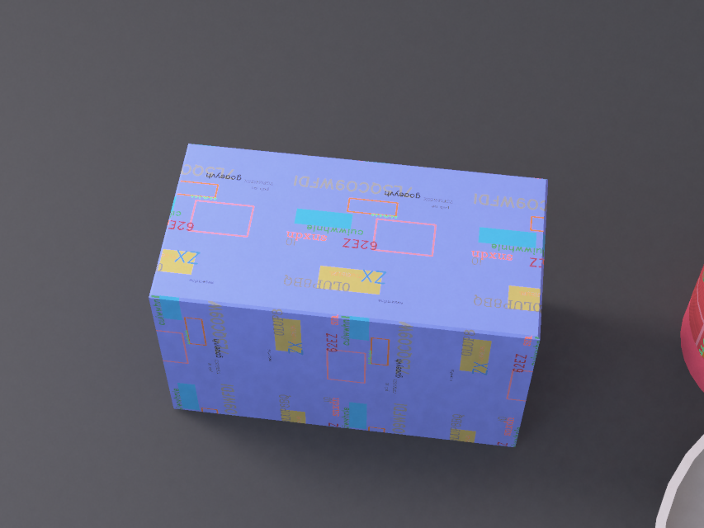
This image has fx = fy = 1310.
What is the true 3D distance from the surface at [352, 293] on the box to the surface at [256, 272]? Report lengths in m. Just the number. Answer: 0.031
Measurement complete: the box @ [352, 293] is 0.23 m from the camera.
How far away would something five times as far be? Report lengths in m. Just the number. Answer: 1.15
